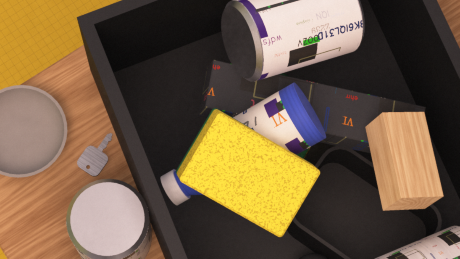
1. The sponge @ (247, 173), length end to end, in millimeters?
107 millimeters
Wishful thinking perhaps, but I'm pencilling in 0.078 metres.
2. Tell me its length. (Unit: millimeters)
107 millimeters
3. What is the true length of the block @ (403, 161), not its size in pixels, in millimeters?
87 millimeters
